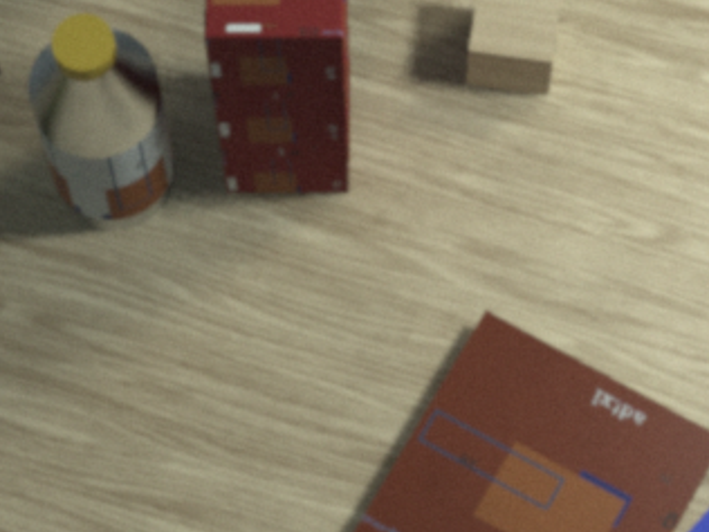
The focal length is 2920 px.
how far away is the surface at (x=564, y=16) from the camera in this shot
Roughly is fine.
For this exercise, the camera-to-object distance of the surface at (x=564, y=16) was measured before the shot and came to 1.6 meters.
1.6 meters

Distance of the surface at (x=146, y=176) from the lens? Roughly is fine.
1.5 meters

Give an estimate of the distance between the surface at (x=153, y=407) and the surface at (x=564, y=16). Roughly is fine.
0.3 meters

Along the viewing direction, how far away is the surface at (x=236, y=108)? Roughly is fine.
1.5 meters

